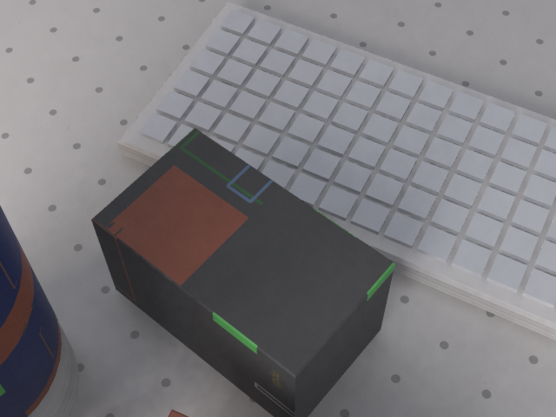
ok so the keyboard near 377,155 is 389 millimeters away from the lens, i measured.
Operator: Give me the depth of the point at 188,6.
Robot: Depth: 463 millimeters.
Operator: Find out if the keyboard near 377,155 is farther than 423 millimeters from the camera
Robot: no
